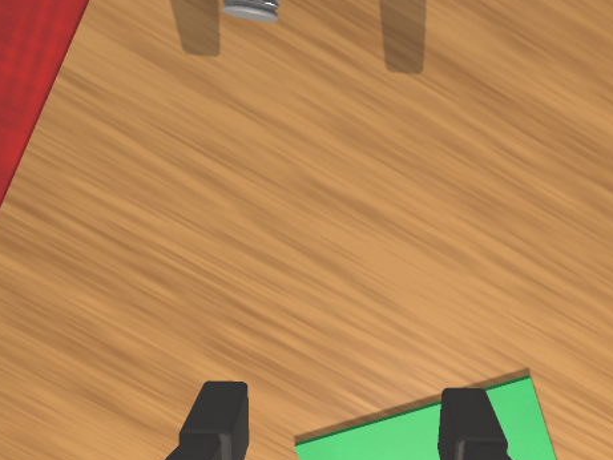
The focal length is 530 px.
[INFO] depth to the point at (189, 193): 0.175 m
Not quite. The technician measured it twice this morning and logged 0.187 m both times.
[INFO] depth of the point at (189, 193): 0.187 m
